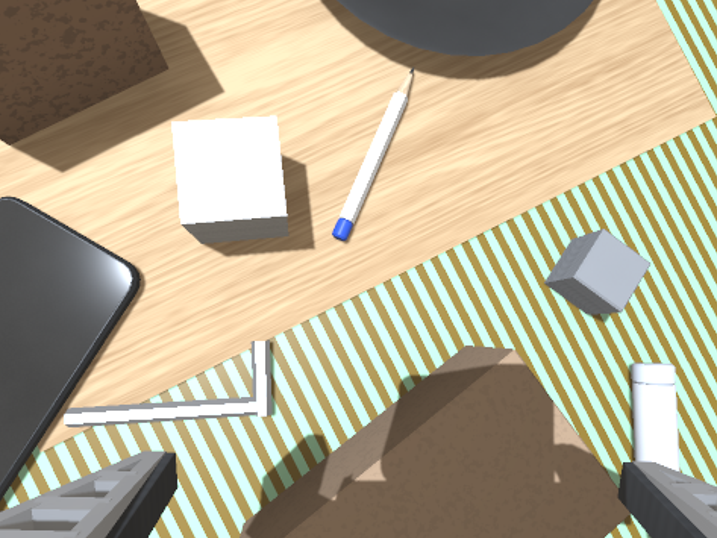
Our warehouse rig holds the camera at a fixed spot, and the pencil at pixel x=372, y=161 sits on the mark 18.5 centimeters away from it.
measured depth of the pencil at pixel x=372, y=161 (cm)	18.5
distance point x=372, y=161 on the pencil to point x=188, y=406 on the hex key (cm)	11.3
